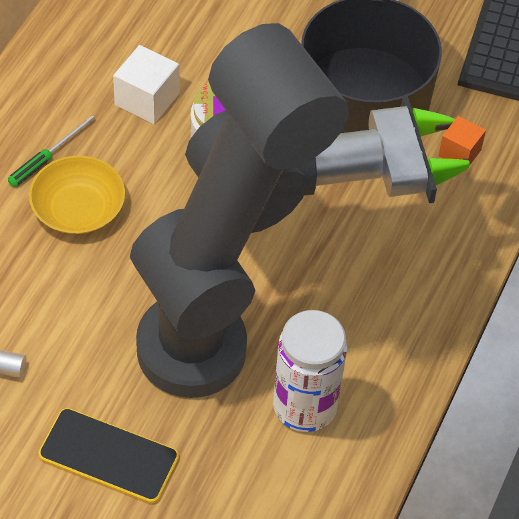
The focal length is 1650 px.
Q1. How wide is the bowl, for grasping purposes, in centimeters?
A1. ~11 cm

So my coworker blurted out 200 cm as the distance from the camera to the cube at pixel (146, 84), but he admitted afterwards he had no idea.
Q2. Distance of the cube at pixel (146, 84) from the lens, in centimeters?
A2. ~201 cm

